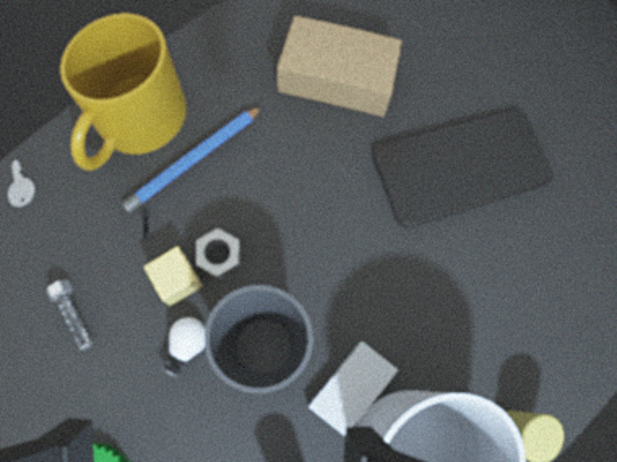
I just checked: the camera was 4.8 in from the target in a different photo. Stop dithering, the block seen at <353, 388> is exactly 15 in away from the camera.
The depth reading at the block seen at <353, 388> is 15 in.
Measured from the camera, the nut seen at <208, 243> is 16.2 in away.
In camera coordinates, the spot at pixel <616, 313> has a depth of 16.6 in.
